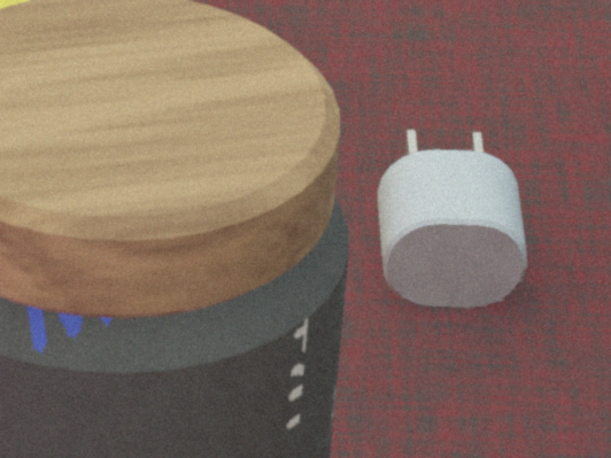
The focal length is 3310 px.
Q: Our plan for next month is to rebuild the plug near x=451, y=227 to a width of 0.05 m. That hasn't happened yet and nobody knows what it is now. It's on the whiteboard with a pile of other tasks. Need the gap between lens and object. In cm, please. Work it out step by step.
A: Real size: about 2.6 cm
Opposite edges: (380, 224), (520, 213)
Apparent size = sqrt((520 - 380)^2 + (224 - 213)^2) = 140 px
Distance from the camera = focal length * real size / apparent size = 3310 * 2.6 / 140 = 61.5 cm
